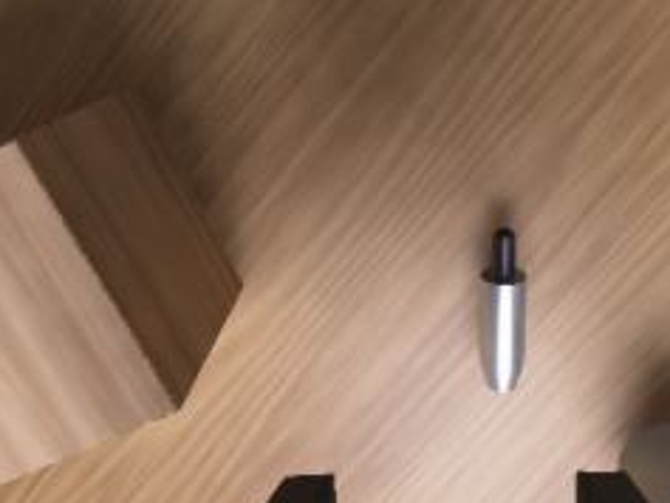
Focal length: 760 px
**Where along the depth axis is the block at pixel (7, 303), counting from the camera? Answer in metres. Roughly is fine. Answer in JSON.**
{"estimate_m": 0.13}

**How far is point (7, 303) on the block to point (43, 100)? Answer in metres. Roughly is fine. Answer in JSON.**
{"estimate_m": 0.06}

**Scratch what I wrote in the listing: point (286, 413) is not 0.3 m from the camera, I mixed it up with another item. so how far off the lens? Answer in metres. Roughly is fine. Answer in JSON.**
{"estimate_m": 0.2}

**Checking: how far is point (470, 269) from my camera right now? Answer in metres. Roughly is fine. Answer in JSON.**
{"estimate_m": 0.18}

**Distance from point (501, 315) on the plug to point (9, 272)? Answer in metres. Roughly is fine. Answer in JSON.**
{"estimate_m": 0.1}

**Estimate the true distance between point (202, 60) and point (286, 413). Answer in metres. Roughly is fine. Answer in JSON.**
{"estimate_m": 0.09}

